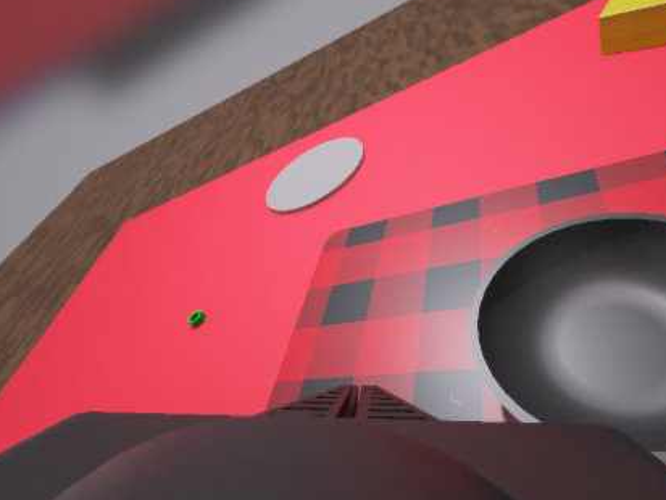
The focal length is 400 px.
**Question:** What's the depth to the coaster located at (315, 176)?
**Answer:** 32.9 centimetres.

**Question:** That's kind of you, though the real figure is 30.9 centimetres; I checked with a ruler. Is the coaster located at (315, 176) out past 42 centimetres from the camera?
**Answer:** No.

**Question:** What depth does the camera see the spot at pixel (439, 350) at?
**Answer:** 14.9 centimetres.

